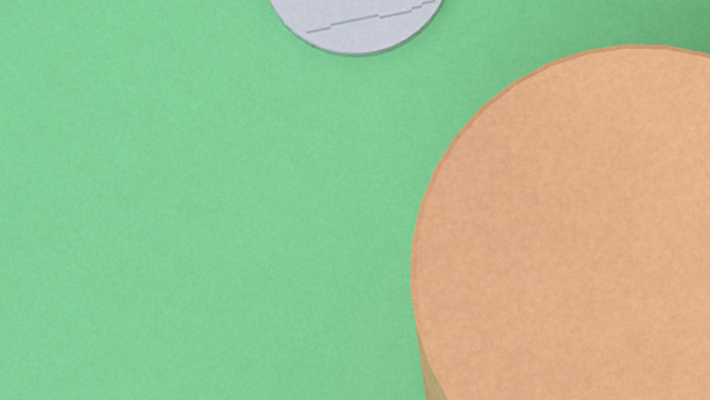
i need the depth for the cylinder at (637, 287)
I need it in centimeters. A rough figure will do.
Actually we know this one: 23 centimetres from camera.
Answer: 23 centimetres, going by the figure you gave.
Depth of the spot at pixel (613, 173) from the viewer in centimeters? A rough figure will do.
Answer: The camera is 23 centimetres from the spot at pixel (613, 173).
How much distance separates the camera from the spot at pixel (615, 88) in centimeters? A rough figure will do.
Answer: 23 centimetres from the camera.
